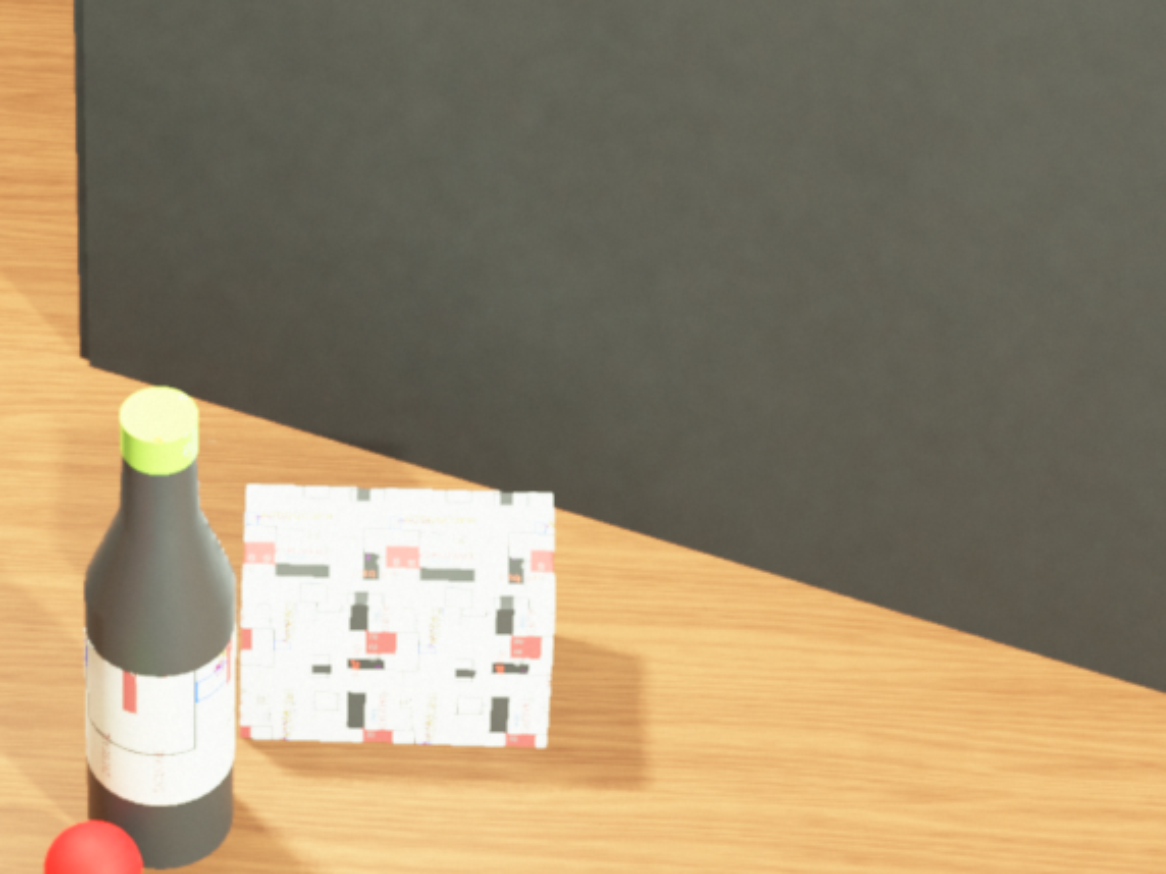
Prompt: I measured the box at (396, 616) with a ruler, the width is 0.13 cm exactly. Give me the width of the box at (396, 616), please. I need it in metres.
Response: Roughly 0.13 m. The 0.13 cm figure must have the wrong number or unit.

